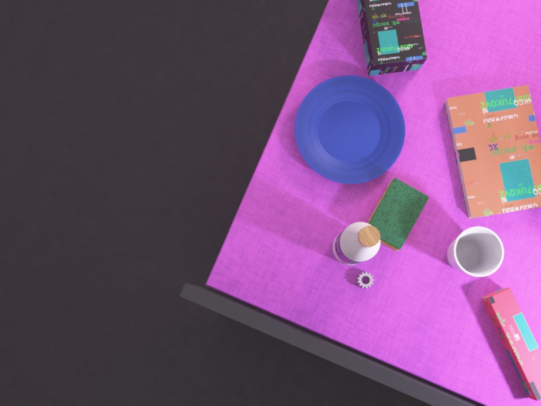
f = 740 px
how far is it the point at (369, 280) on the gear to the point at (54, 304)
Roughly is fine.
about 122 cm
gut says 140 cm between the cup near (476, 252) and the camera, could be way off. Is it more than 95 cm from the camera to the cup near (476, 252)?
yes
